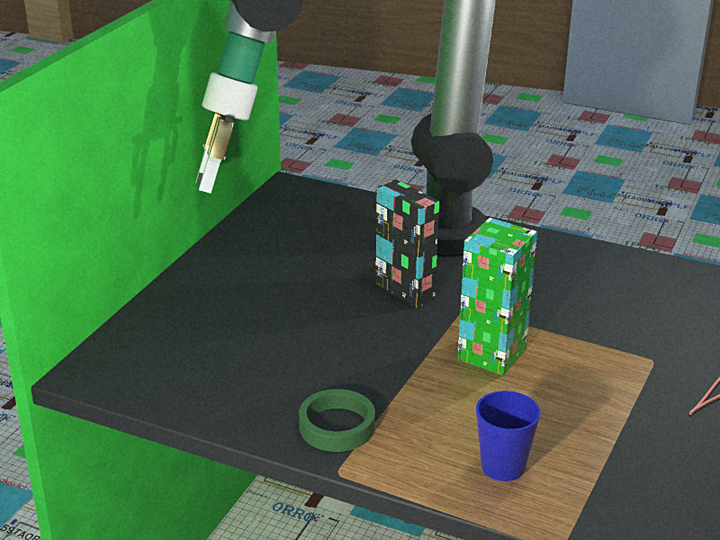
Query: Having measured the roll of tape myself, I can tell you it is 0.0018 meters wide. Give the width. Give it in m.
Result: Roughly 0.09 meters. The 0.0018 meters figure must have the wrong number or unit.
